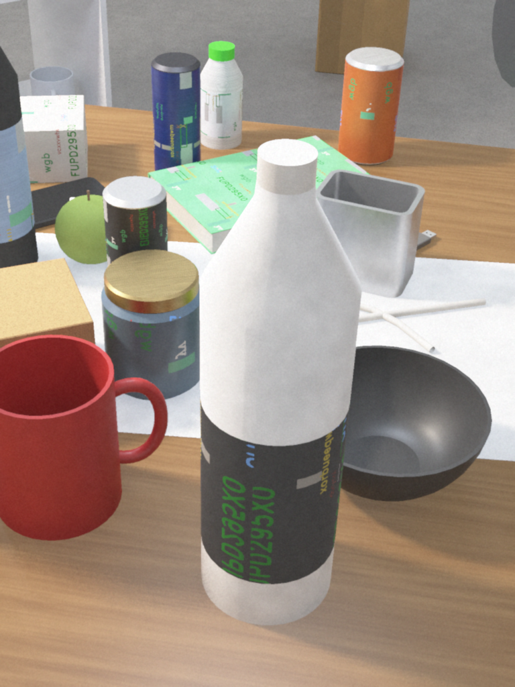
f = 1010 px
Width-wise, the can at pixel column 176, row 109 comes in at 0.051 m.
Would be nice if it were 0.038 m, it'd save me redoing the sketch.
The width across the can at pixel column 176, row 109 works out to 0.051 m.
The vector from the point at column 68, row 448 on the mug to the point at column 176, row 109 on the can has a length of 0.537 m.
